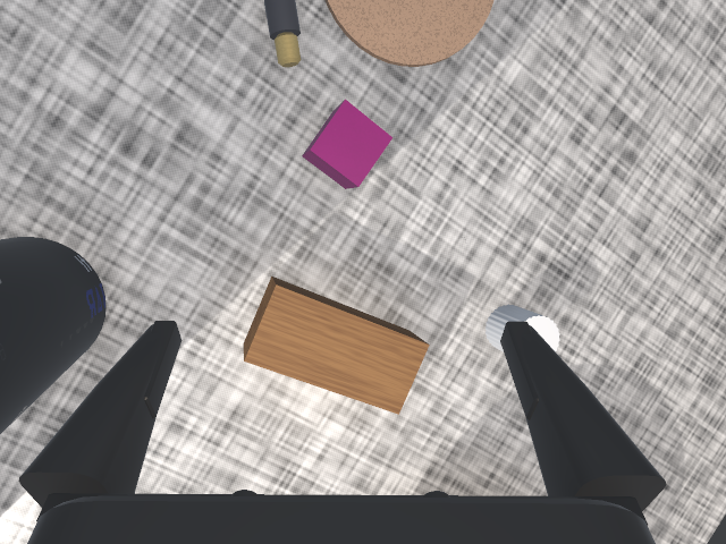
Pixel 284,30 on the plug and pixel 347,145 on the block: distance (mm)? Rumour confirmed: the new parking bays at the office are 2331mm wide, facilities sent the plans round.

63mm

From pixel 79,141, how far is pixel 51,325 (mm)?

104mm

